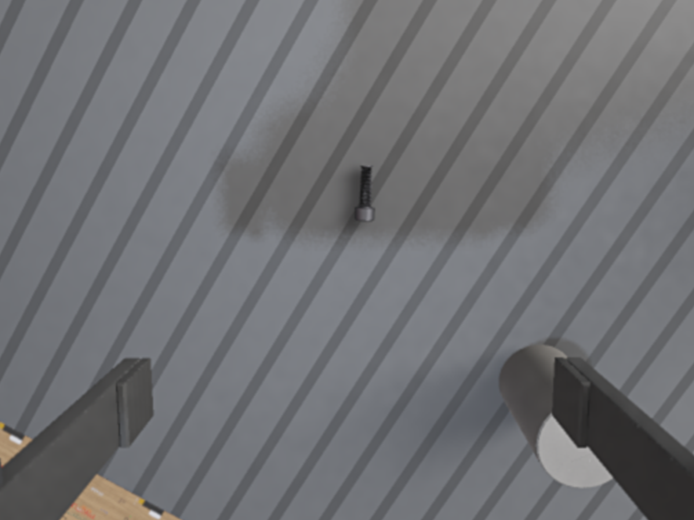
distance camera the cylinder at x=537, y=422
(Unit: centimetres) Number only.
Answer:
23.4
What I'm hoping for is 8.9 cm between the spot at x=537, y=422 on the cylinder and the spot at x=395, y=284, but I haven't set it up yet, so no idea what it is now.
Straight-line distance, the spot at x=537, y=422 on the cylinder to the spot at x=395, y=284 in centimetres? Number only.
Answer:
8.7
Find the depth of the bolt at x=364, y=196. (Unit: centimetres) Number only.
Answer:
26.5
